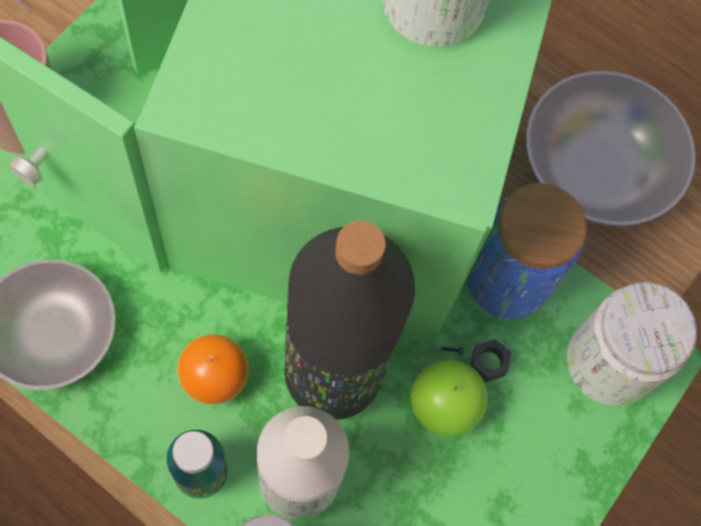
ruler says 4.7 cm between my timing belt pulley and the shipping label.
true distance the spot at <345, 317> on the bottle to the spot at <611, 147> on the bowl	46 cm
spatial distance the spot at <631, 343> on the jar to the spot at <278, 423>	29.3 cm
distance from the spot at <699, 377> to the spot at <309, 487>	103 cm
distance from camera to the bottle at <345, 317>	69.8 cm
